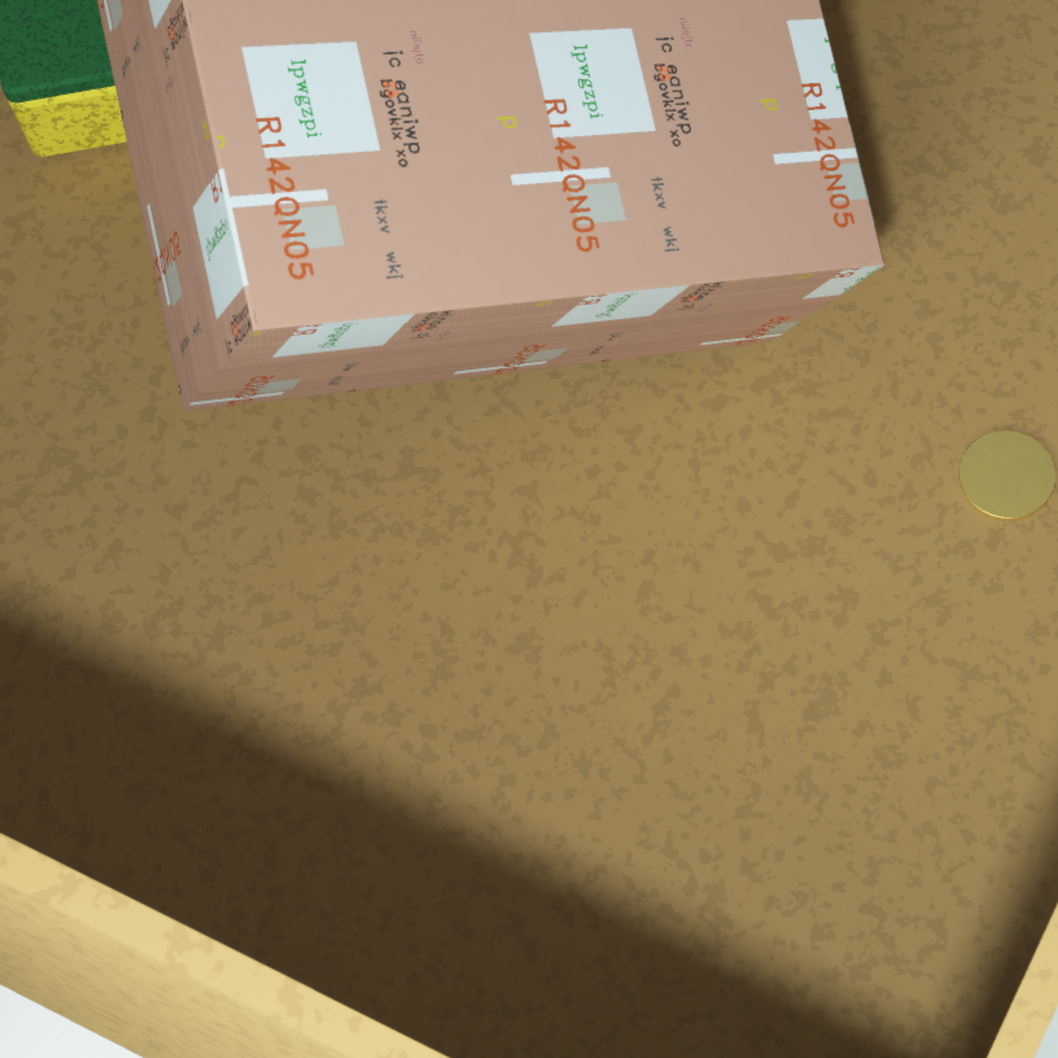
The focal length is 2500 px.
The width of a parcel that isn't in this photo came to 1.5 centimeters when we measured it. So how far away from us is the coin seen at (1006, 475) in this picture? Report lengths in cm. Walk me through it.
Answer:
Real size ~ 2.5 cm
Opposite edges: (958, 475), (1056, 475)
Apparent size = 1056 - 958 = 98 px
Distance from the camera = focal length * real size / apparent size = 2500 * 2.5 / 98 = 63.8 cm
